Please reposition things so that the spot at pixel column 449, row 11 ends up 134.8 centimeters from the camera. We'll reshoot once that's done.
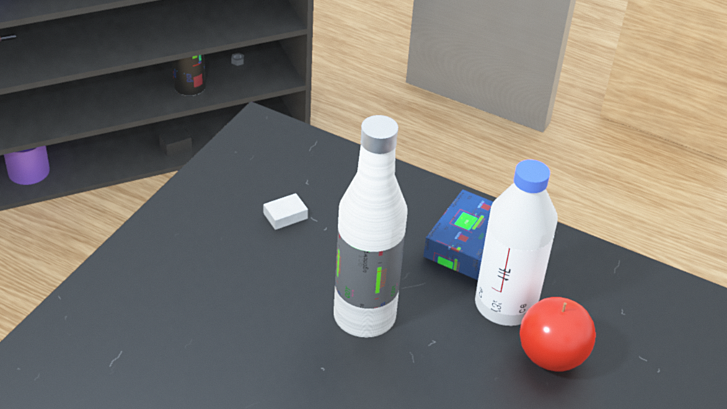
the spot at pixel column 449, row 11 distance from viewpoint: 253 centimeters
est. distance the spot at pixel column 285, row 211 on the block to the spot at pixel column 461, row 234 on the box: 18.2 centimeters
